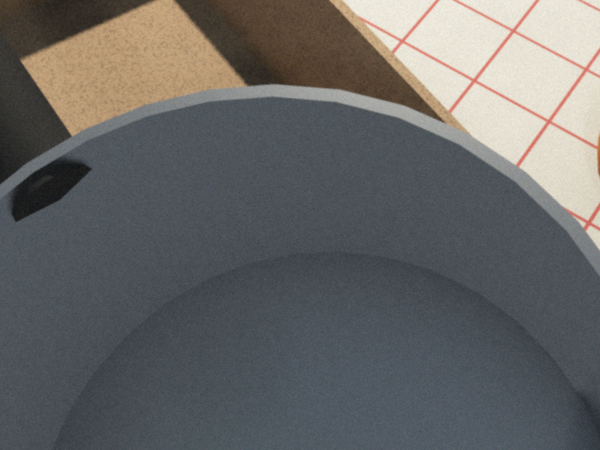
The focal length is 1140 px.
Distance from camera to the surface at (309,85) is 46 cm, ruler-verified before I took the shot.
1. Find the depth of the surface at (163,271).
about 31.6 cm
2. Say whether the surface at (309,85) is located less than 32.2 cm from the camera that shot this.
no
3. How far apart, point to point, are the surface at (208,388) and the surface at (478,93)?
about 23 cm
